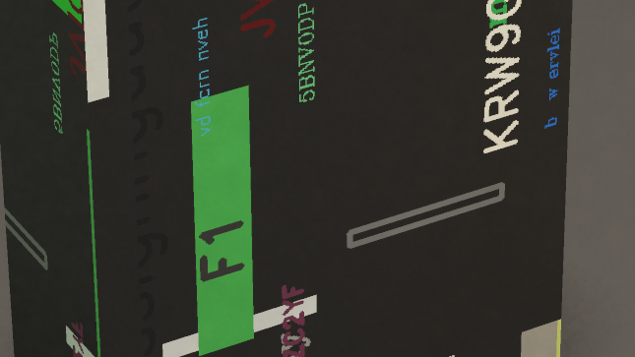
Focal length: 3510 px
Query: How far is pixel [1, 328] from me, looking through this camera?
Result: The camera is 69.9 centimetres from pixel [1, 328].
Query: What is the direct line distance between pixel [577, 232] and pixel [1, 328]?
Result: It comes to 12.1 centimetres.
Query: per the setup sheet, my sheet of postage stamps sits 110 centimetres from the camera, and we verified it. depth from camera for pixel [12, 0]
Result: It's about 58.8 centimetres away.
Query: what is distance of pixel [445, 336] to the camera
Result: About 63.6 centimetres.
